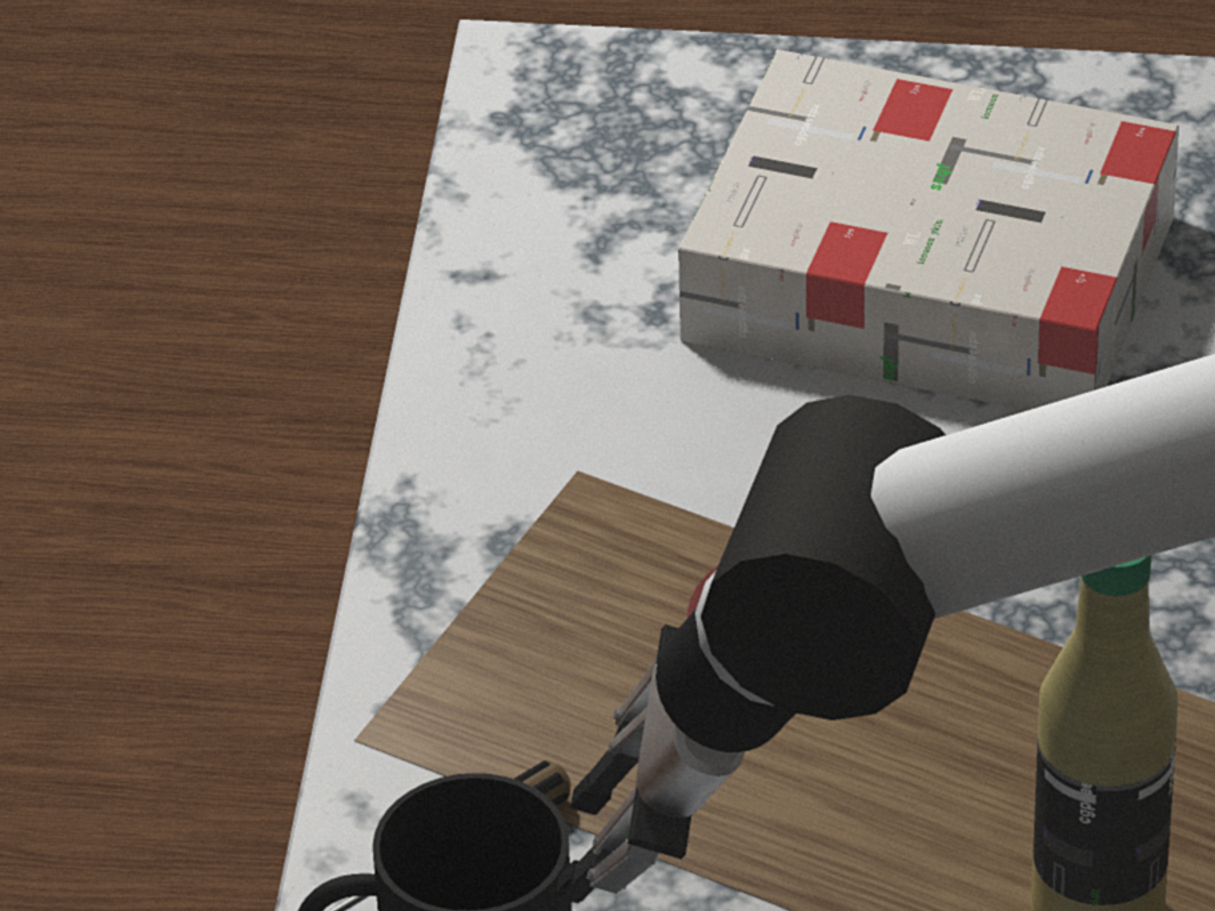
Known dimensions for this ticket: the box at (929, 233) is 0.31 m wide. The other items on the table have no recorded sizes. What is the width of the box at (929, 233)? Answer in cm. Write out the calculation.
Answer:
True size = 31.0 cm (as stated)
Answer: 31.0 cm
